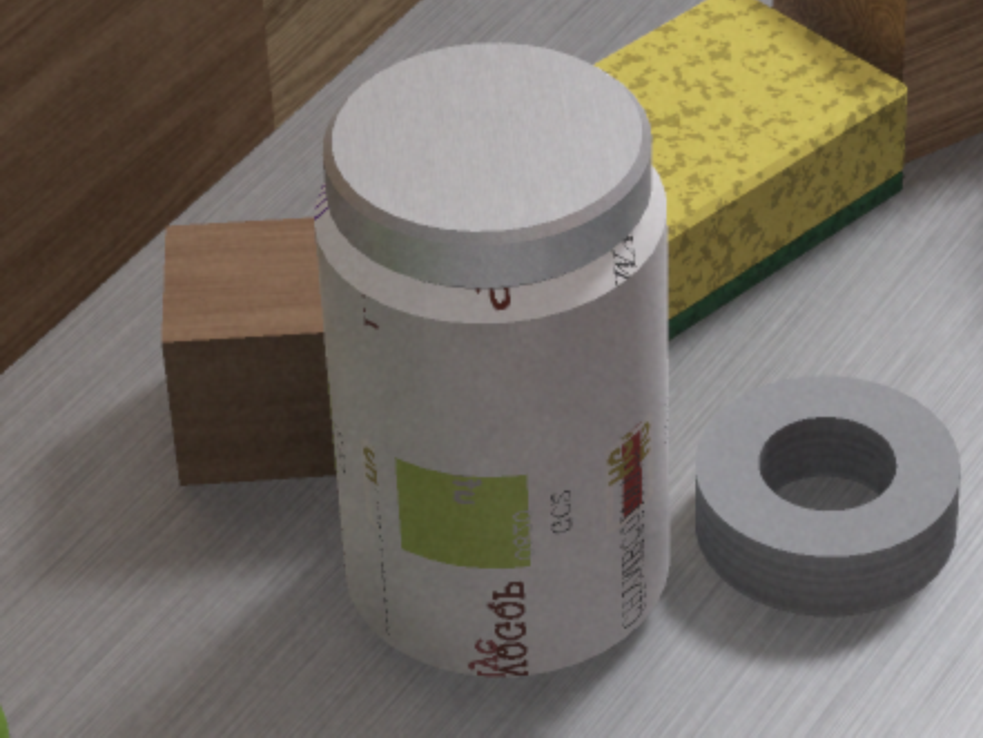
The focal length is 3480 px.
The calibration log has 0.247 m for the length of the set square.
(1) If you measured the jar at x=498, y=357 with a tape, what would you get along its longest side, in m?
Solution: 0.14 m
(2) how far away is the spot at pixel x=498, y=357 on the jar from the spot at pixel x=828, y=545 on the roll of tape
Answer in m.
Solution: 0.11 m
